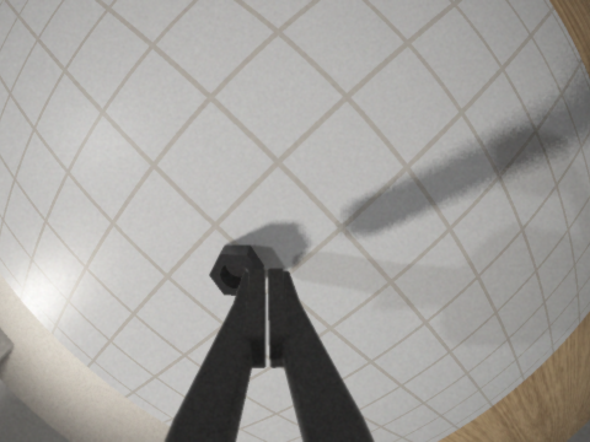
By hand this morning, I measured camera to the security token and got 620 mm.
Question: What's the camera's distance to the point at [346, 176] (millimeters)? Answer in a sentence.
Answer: The z-distance from the camera to the point at [346, 176] is 108 mm.

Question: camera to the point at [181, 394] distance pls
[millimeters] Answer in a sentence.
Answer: The camera depth at the point at [181, 394] is 148 mm.

